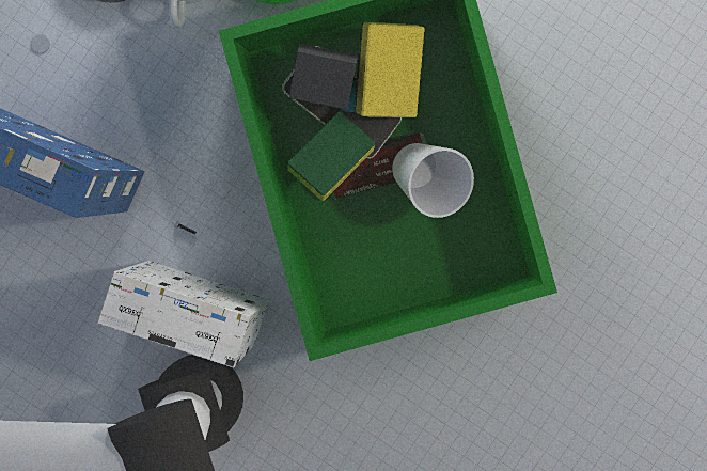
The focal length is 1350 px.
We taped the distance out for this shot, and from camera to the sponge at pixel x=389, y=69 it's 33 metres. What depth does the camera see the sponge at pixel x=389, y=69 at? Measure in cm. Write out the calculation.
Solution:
33 metres can't be right, so I'll go by the picture.
Actual size ≈ 11.1 cm
Opposite edges: (385, 116), (392, 24)
Size in pixels = sqrt((392 - 385)^2 + (116 - 24)^2) = 92 px
Depth = focal length * actual size / size in pixels = 1350 * 11.1 / 92 = 162.9 cm
